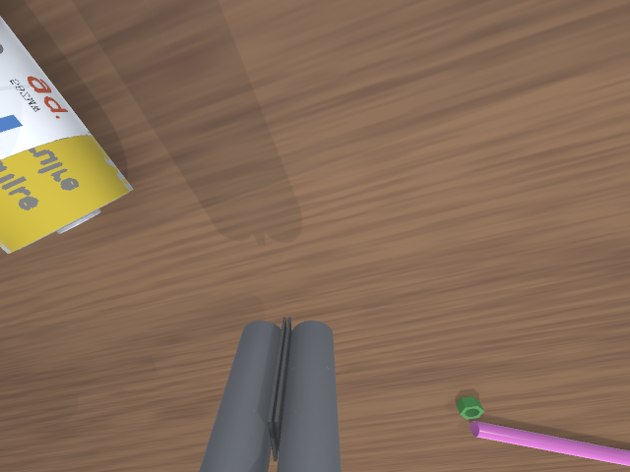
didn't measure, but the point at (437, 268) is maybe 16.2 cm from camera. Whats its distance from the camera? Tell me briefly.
Roughly 10.4 cm.
